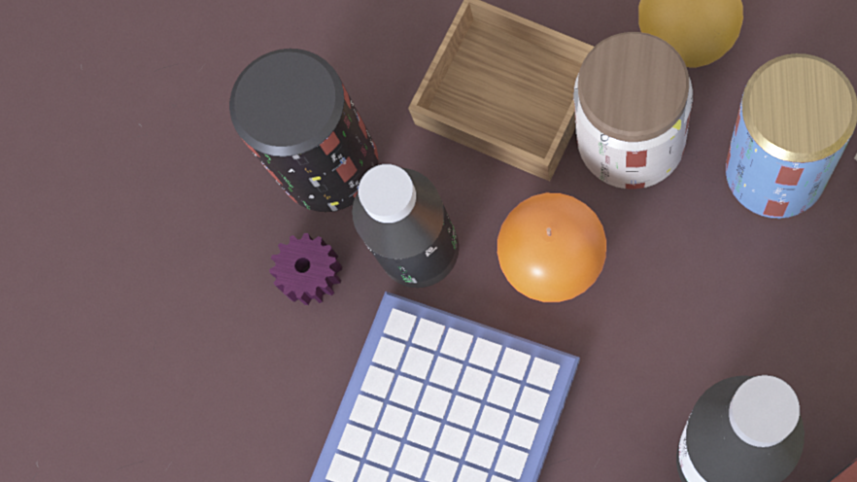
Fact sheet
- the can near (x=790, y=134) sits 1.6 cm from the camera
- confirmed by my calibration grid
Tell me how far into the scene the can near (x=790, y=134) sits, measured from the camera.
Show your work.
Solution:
1.6 cm can't be right, so I'll go by the picture.
True size ≈ 6.3 cm
Edges: (739, 111), (838, 160)
Size in pixels = √((838 − 739)² + (160 − 111)²) = 110 px
Focal length ≈ 1310 px
Distance = focal length × true size / size in pixels = 1310 × 6.3 / 110 = 75.0 cm
